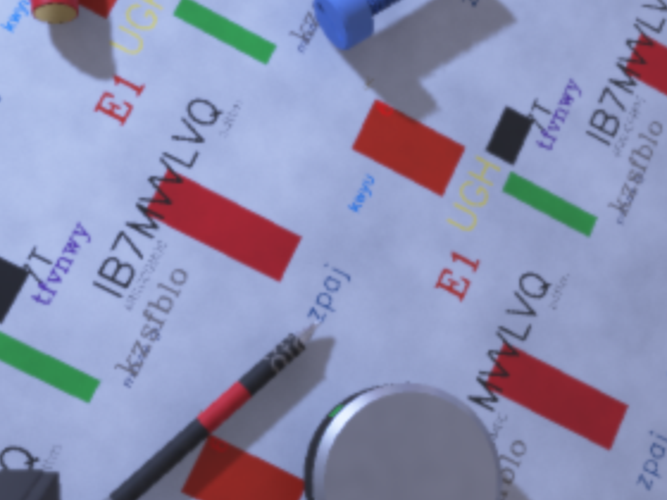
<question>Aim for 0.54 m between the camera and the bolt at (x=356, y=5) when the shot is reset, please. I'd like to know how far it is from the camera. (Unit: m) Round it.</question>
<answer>About 0.41 m.</answer>
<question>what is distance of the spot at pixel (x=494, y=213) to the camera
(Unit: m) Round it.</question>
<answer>About 0.43 m.</answer>
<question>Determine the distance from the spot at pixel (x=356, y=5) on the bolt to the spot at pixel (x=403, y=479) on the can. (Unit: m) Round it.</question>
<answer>About 0.22 m.</answer>
